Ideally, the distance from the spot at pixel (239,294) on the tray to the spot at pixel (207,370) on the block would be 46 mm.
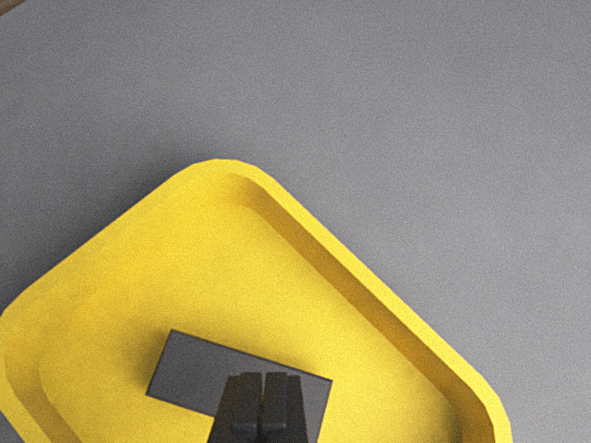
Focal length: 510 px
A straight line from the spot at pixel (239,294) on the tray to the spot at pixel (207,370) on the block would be 41 mm long.
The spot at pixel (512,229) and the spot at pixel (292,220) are 113 mm apart.
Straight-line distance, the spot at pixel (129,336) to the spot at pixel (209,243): 51 mm.
